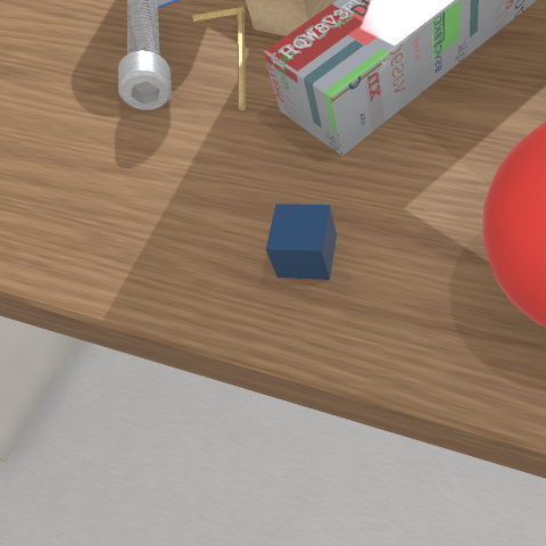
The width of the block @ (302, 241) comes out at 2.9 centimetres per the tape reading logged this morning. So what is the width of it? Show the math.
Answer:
Real size = 2.9 cm (your figure)
So the width is 2.9 cm.
